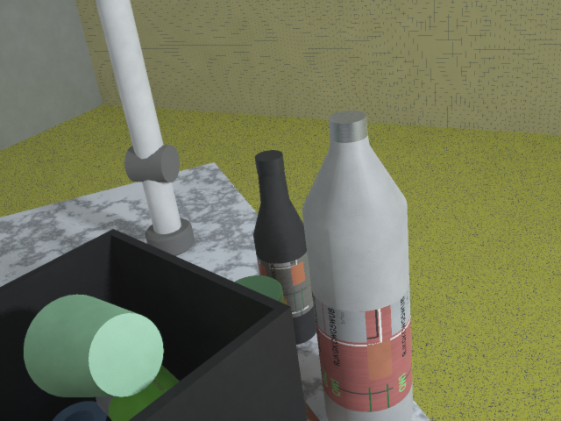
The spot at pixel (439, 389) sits 164 cm from the camera.
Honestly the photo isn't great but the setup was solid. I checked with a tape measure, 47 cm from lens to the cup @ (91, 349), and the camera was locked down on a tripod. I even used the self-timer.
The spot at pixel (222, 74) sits 429 cm from the camera.
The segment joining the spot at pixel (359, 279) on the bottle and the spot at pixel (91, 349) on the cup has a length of 23 cm.
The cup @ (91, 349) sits 47 cm from the camera.
